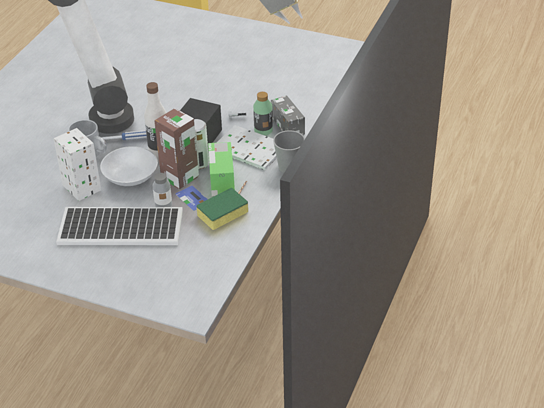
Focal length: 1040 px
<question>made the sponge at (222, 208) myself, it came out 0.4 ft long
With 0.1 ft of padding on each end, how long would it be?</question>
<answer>0.6 ft</answer>
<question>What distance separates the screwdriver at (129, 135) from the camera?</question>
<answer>9.6 ft</answer>
